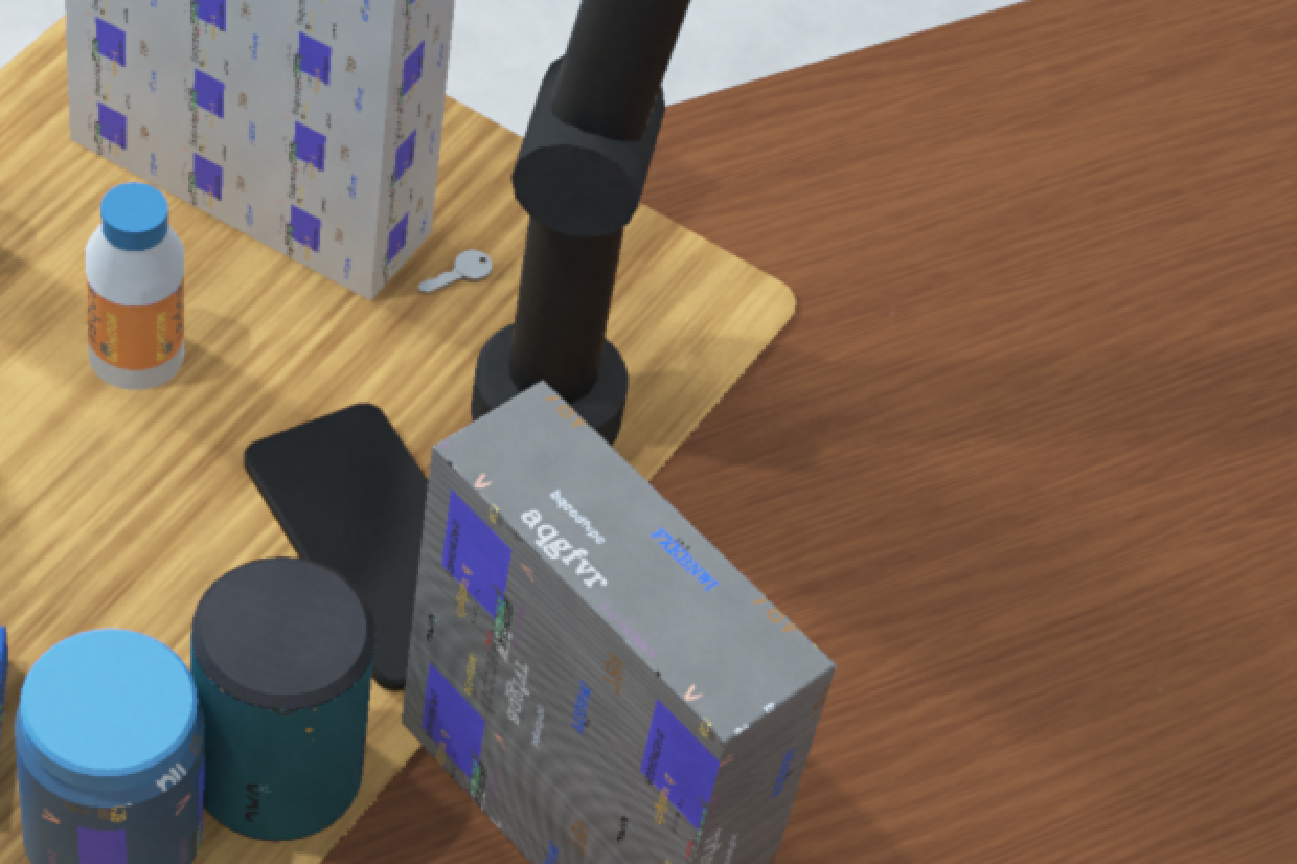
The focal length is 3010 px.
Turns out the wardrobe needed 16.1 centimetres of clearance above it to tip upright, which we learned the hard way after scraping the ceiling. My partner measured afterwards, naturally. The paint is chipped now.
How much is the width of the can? Measured across, the can comes to 6.8 centimetres.
